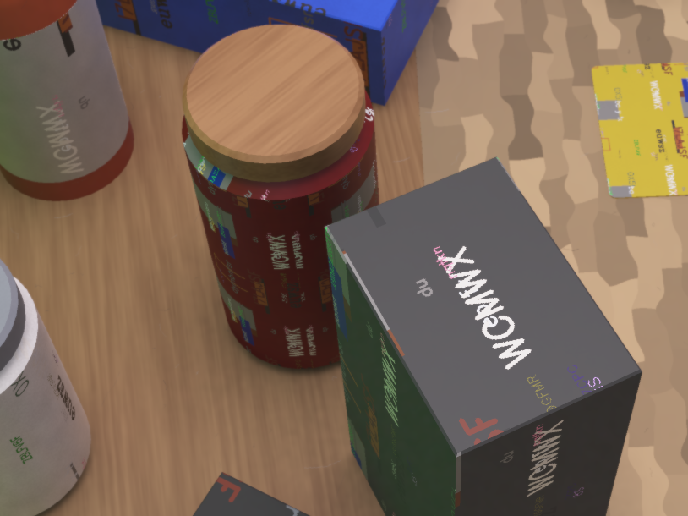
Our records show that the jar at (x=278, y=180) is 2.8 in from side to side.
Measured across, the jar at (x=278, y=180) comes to 2.8 in.
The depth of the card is 27 in.
